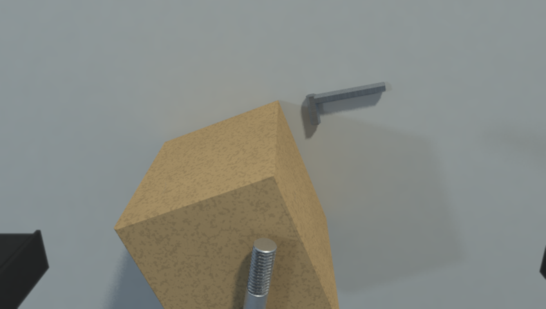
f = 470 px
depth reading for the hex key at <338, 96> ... 26.6 centimeters
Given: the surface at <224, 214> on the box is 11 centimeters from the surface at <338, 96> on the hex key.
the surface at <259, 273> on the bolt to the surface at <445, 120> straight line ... 15.4 centimeters
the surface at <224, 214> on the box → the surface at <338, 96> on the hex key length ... 11 centimeters
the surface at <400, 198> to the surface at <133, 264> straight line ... 18.8 centimeters
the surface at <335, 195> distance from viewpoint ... 30.6 centimeters
